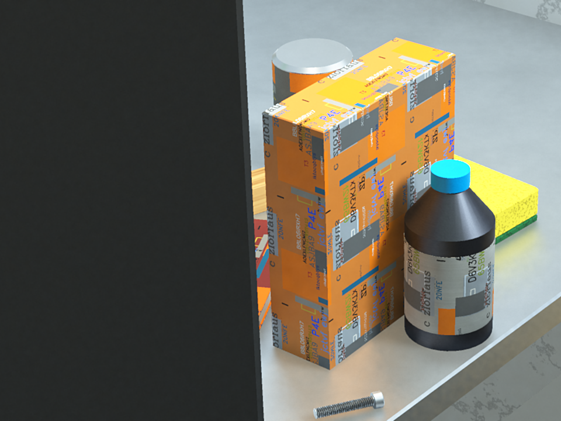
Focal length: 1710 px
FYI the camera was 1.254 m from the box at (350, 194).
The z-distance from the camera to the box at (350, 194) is 1.254 m.
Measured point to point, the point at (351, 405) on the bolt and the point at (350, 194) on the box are 0.155 m apart.
